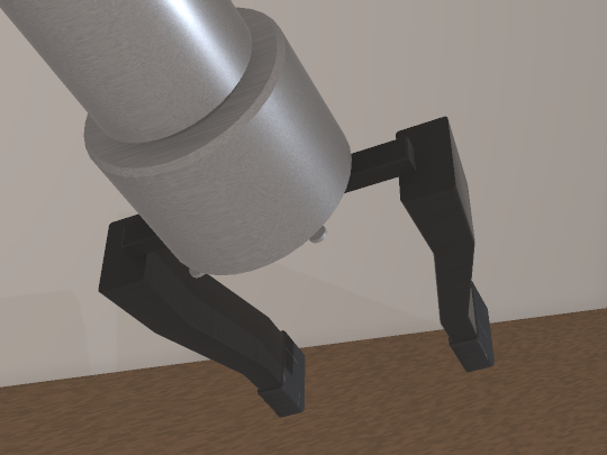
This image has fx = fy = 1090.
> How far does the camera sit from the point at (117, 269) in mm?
Roughly 307 mm from the viewpoint.
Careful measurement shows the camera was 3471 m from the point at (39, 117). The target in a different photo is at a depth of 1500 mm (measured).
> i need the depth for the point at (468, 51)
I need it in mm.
The point at (468, 51) sits about 4321 mm away.
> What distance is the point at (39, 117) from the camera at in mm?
It looks closer to 3471 mm, so I'd double-check that 3471 m.
